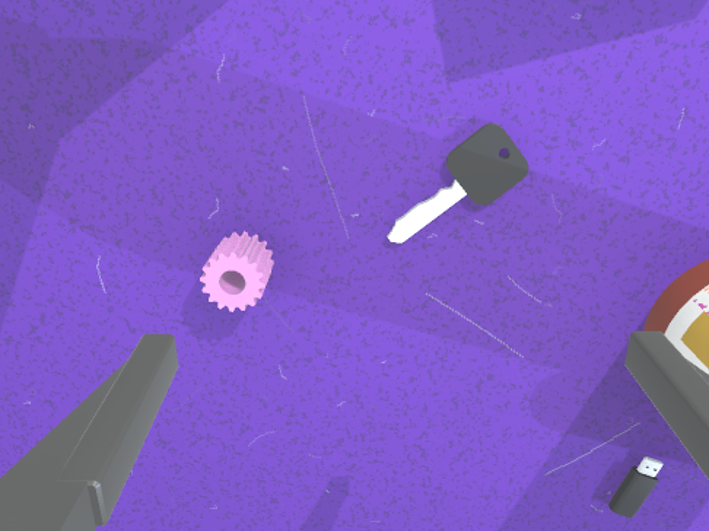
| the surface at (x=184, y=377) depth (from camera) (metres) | 0.26 |
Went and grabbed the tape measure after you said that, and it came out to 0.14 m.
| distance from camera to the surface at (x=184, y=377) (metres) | 0.14 |
